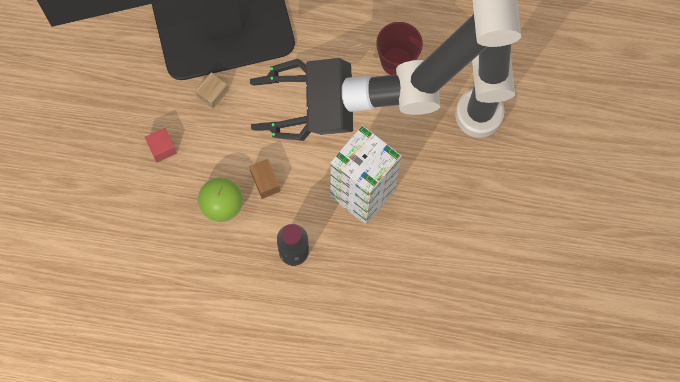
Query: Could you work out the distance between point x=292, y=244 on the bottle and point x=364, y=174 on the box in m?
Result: 0.17 metres
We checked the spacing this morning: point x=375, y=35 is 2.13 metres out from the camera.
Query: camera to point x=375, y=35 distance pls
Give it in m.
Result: 2.13 metres
